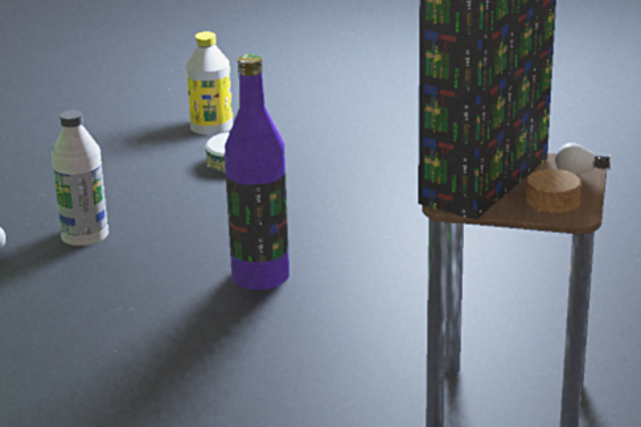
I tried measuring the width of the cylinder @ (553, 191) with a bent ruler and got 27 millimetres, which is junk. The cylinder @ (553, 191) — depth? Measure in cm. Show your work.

Real size ≈ 4.9 cm
Endpoints: (526, 191), (579, 191)
Size in pixels = 579 − 526 = 53 px
Focal length ≈ 1290 px
Distance = focal length × real size / size in pixels = 1290 × 4.9 / 53 = 119.3 cm
